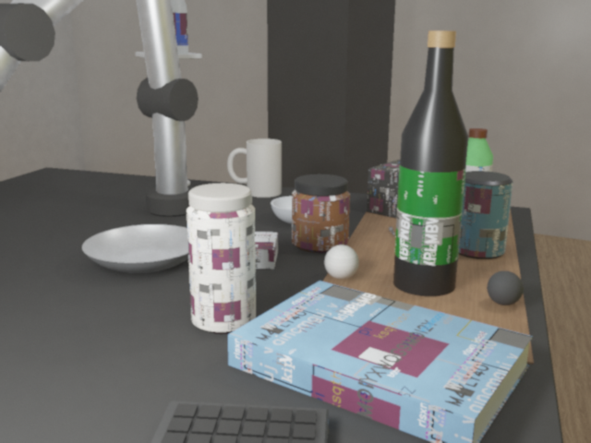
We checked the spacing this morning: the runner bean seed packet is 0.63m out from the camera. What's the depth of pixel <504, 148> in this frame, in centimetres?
340.5

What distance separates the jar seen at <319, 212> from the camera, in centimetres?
87.2

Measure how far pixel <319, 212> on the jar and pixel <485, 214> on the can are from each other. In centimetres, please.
22.1

